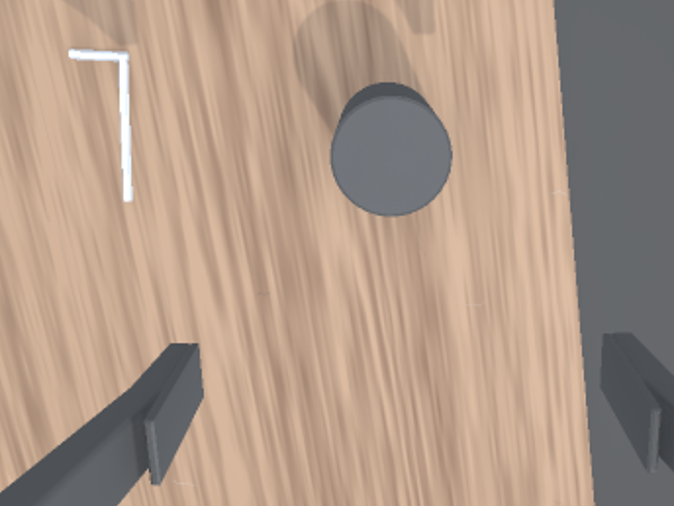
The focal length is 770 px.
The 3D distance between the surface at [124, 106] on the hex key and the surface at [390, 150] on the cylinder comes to 0.115 metres.
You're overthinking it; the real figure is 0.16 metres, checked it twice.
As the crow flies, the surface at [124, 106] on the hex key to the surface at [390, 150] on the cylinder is 0.16 metres.
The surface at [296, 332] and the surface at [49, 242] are 0.144 metres apart.
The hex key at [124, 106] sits 0.411 metres from the camera.
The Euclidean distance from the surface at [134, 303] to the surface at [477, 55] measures 0.233 metres.
